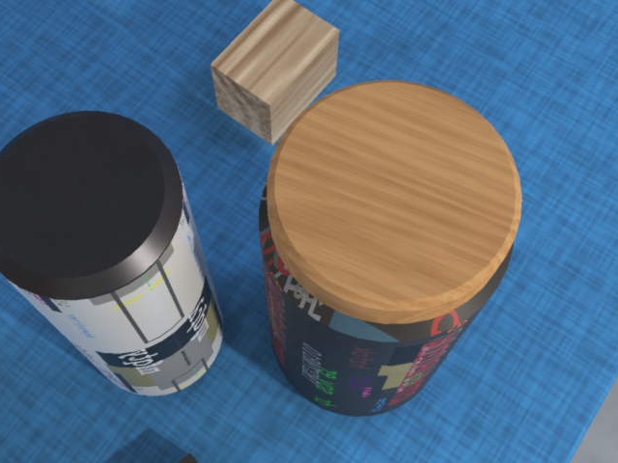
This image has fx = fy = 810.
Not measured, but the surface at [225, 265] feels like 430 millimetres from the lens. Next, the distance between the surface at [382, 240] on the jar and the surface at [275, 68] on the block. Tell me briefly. Approximately 160 millimetres.
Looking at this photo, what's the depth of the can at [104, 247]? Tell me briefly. 199 millimetres, roughly.
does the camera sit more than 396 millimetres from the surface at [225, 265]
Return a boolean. false
